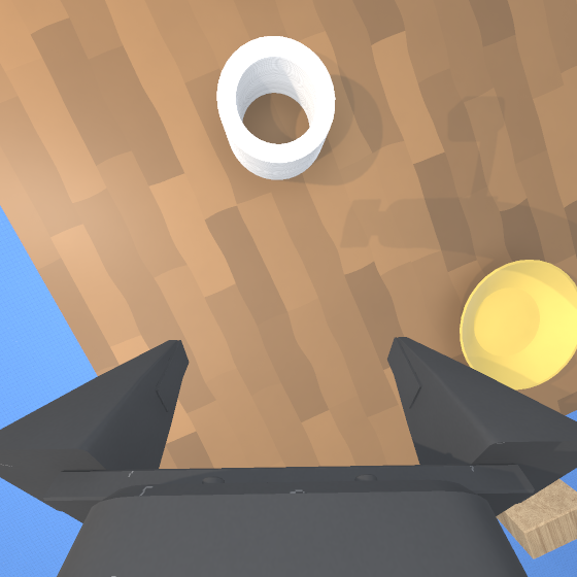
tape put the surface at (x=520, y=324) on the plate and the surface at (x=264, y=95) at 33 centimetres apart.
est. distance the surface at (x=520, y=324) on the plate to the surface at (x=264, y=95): 33 centimetres
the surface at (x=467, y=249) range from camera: 24 centimetres
